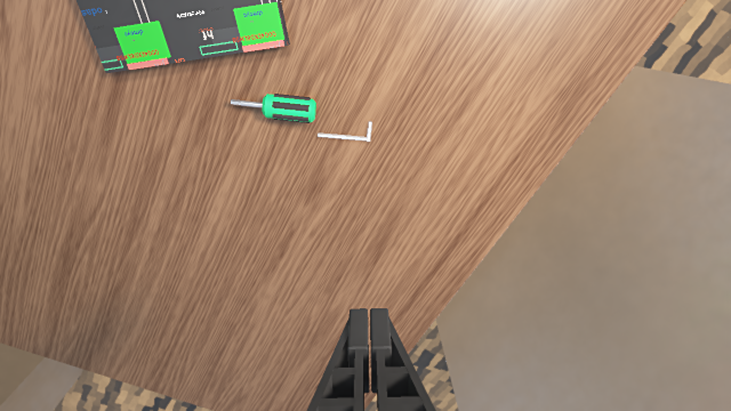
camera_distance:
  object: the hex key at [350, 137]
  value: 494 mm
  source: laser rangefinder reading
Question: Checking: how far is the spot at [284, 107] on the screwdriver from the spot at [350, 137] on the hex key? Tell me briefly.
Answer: 88 mm

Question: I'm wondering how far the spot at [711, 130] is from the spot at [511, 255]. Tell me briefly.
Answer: Straight line: 534 mm.

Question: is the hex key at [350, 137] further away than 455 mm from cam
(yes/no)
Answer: Yes

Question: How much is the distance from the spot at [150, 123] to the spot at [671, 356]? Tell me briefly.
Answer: 844 mm

